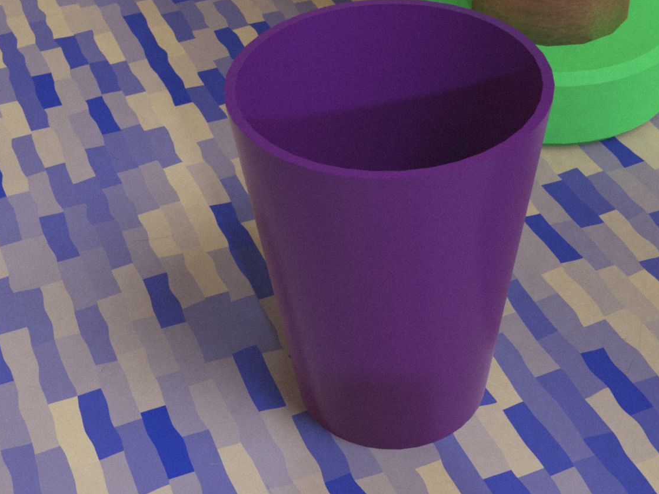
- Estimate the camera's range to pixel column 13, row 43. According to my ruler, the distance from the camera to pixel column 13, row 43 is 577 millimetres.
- 577 millimetres
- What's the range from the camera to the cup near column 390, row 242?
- 305 millimetres
